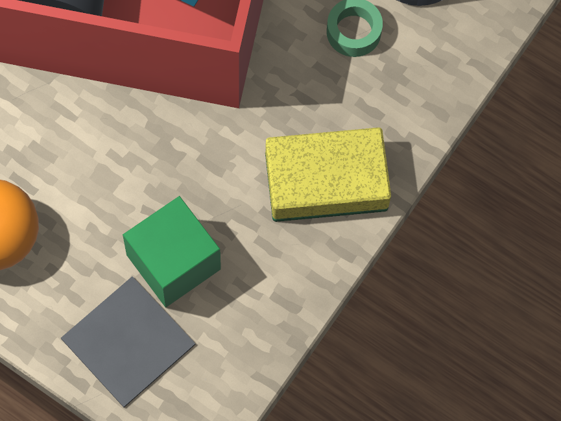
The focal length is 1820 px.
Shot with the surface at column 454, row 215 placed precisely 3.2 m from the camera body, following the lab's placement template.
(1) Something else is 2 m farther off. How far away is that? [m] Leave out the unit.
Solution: 5.2
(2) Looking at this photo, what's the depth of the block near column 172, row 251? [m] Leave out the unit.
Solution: 1.96
